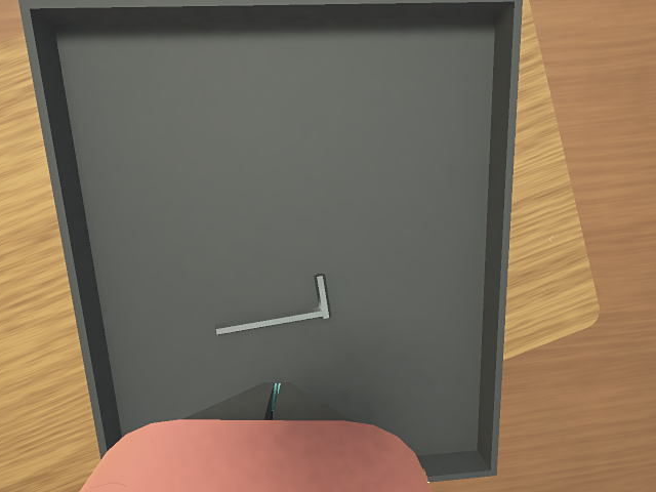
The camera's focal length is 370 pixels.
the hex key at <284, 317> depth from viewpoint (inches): 9.6
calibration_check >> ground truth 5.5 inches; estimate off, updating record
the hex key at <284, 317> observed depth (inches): 5.5
